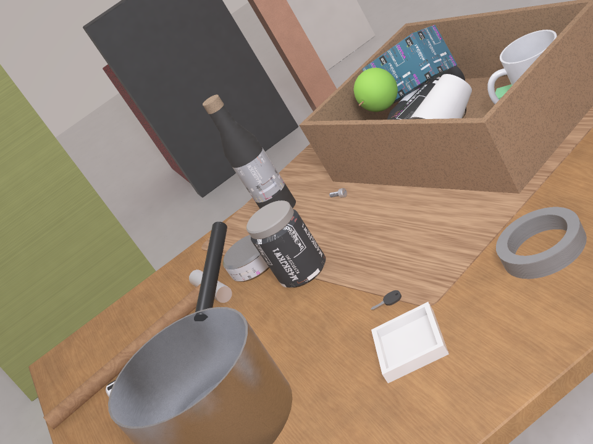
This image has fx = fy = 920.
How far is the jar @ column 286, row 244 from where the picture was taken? Approx. 131.1 centimetres
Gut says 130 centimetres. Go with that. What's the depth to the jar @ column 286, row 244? Approx. 131.1 centimetres
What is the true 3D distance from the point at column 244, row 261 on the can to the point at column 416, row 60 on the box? Approx. 41.9 centimetres
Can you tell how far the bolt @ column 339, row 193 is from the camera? Approx. 149.8 centimetres
